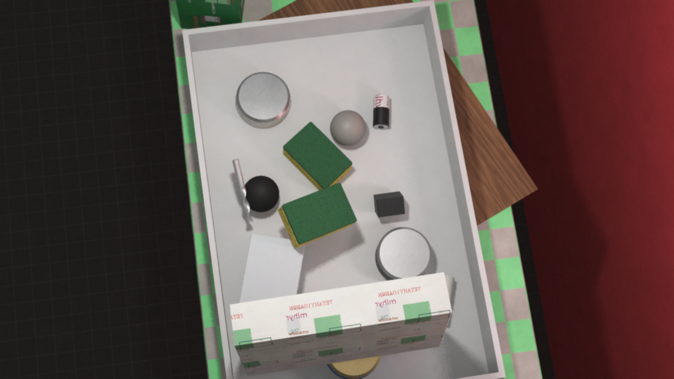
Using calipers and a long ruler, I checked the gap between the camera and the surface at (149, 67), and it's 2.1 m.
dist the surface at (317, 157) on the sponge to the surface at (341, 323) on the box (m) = 0.28
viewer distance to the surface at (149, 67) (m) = 2.1
